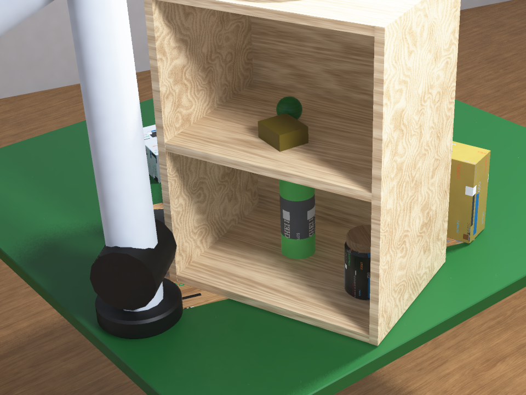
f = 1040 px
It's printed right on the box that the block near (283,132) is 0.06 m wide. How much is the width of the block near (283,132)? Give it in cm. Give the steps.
True span ≈ 6.0 cm (your figure)
Answer: 6.0 cm
